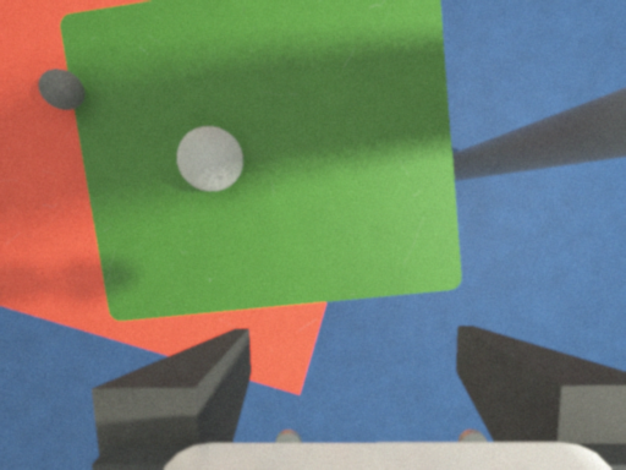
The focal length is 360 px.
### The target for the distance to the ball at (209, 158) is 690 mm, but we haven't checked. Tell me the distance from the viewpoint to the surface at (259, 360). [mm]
411 mm

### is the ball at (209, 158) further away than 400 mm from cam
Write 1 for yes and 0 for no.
0

